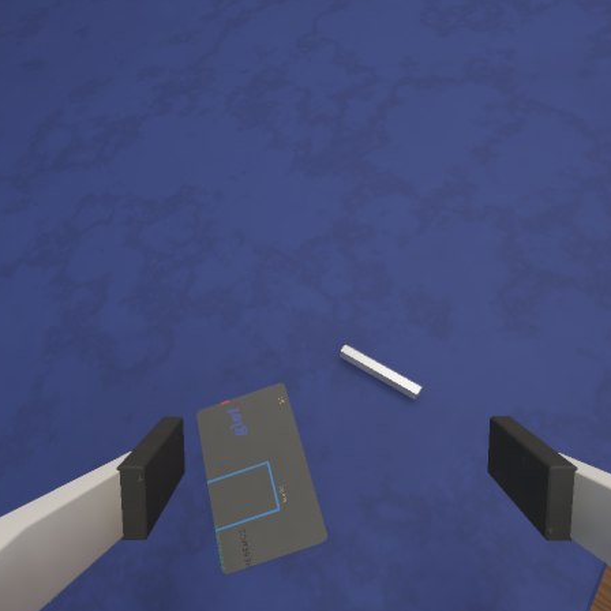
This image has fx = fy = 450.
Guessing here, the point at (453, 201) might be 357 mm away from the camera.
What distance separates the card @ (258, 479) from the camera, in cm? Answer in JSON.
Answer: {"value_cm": 23.3}
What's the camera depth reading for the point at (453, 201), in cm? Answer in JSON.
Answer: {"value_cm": 30.8}
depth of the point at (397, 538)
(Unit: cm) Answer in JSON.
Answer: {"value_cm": 21}
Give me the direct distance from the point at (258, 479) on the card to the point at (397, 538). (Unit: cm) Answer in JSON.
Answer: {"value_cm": 7.4}
